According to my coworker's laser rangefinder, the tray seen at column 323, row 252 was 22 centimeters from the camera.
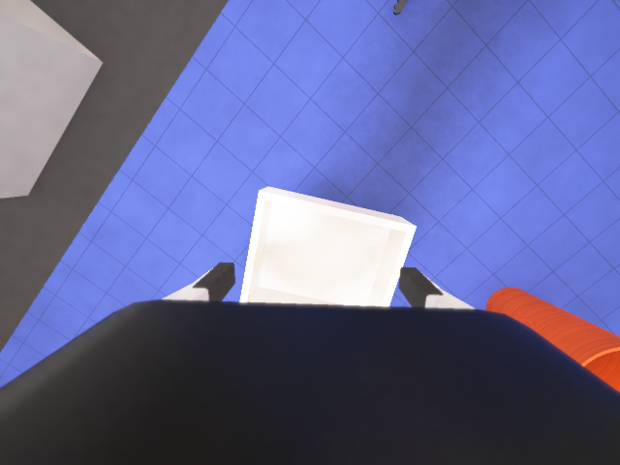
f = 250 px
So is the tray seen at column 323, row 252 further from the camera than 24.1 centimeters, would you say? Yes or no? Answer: No
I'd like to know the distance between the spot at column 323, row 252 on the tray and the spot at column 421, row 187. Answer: 9.7 centimeters
